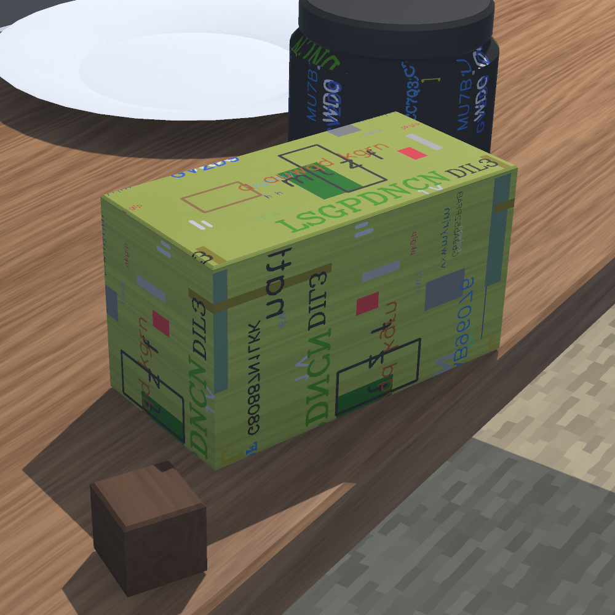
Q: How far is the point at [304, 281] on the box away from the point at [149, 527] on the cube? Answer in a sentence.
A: Measured point to point, the point at [304, 281] on the box and the point at [149, 527] on the cube are 9.7 cm apart.
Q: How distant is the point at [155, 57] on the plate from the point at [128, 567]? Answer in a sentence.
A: Taking depth into account, the point at [155, 57] on the plate and the point at [128, 567] are 44.3 cm apart.
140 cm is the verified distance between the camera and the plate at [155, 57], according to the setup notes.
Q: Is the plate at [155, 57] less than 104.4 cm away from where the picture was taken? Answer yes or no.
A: no
